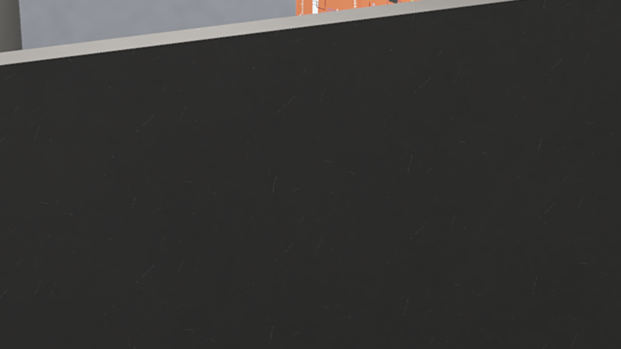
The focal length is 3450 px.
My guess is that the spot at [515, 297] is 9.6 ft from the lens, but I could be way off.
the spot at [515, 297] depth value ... 6 ft.
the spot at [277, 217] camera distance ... 5.7 ft.
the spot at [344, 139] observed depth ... 5.7 ft.
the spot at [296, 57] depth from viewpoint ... 5.6 ft.
